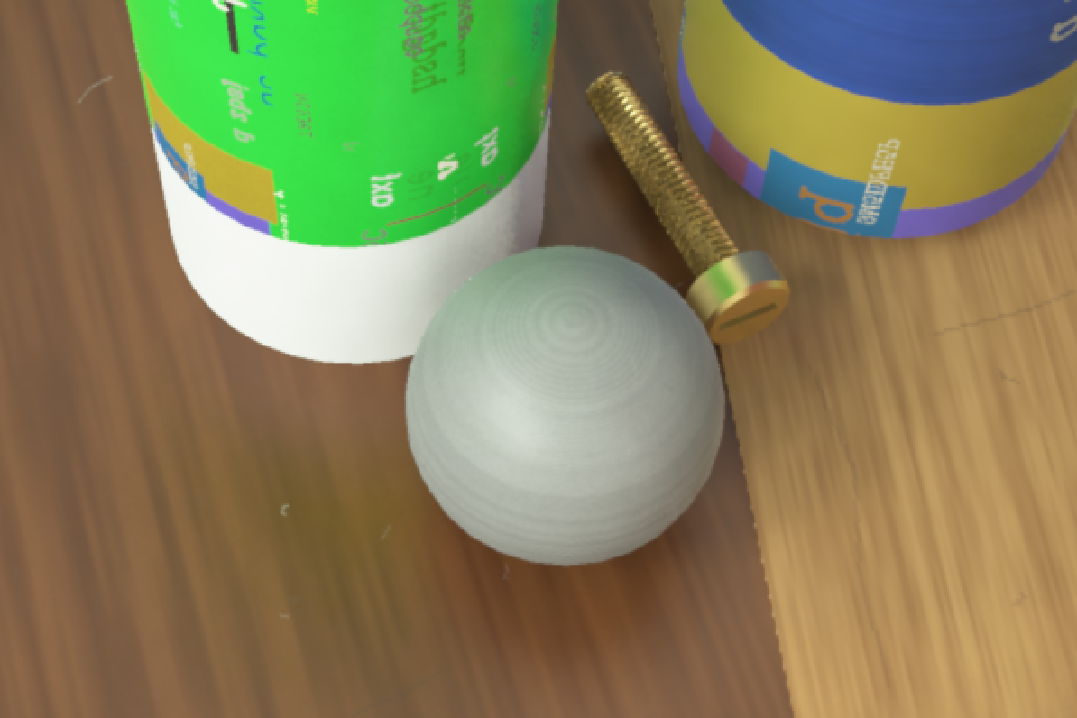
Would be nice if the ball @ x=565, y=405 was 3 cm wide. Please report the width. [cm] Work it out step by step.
Depth: about 37.4 cm
Edge pixels: (406, 405), (724, 405)
Apparent size = 724 - 406 = 318 px
Focal length: about 2170 px
Actual size = depth * apparent size / focal length = 37.4 * 318 / 2170 = 5.5 cm
